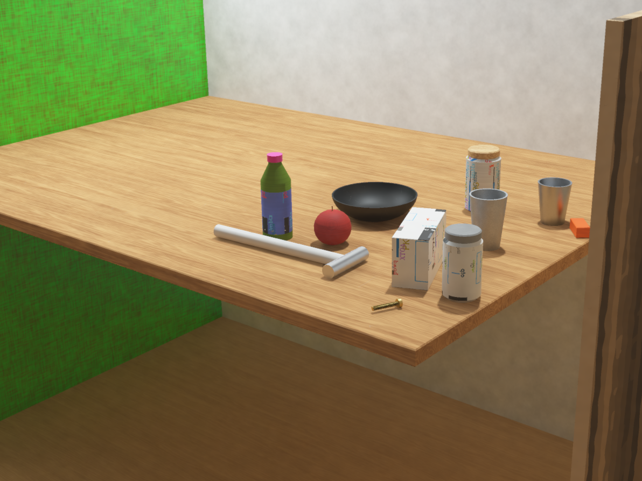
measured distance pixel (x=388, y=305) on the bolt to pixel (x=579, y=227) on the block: 0.51 m
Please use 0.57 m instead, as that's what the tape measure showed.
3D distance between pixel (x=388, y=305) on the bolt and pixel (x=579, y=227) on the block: 0.57 m
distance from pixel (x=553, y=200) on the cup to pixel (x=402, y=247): 0.49 m
